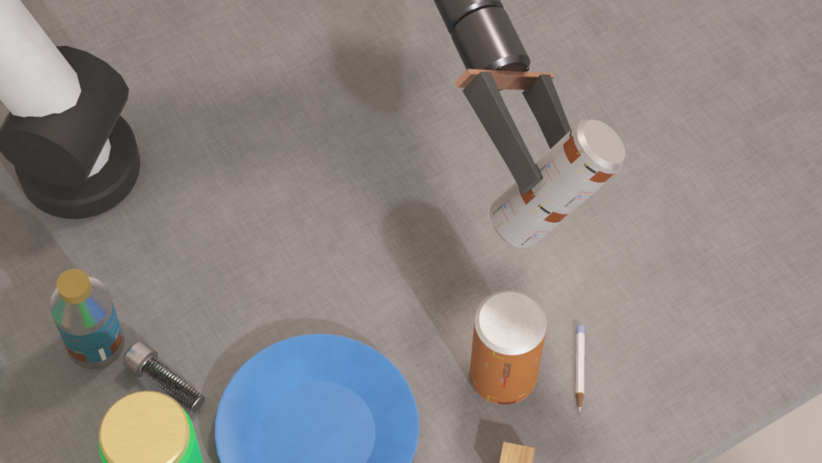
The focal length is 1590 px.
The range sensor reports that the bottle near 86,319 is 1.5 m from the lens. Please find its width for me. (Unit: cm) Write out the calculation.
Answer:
Distance = 150.0 cm (from the question)
Edges: (57, 328), (114, 308)
Span in pixels = √((114 - 57)² + (328 - 308)²) = 60 px
Real span = distance · span in pixels / focal length = 150.0 · 60 / 1590 = 5.7 cm
